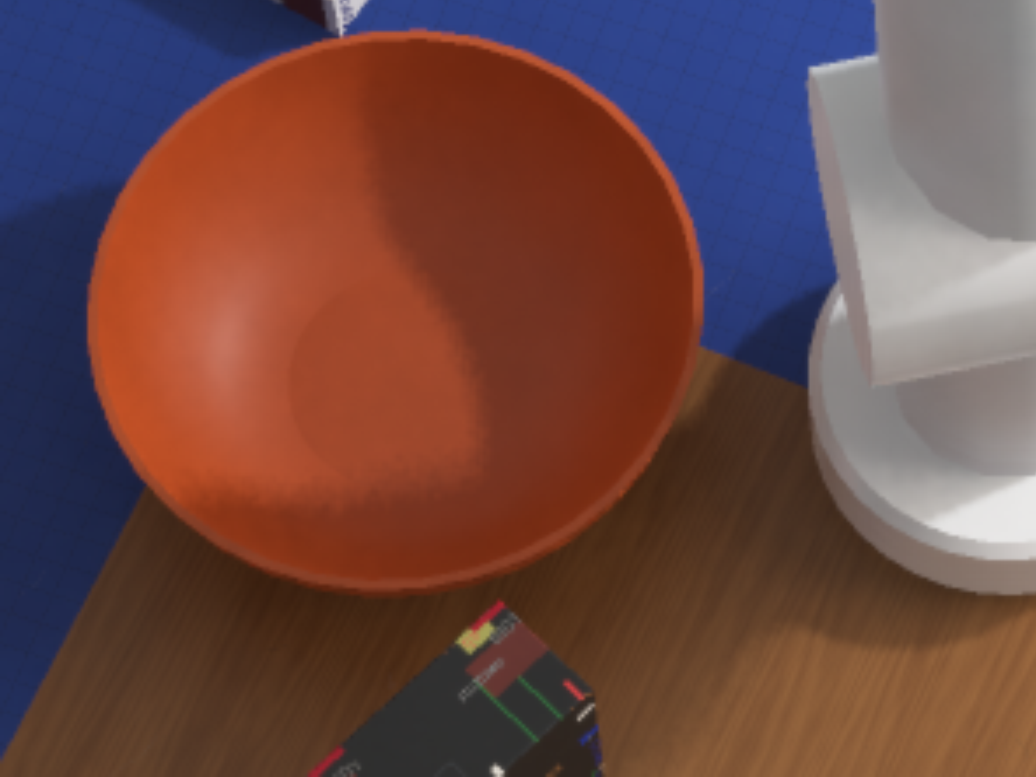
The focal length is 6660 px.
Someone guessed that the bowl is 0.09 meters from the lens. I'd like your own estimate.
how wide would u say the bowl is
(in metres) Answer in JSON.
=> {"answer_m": 0.18}
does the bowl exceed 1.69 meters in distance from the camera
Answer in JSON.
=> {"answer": true}
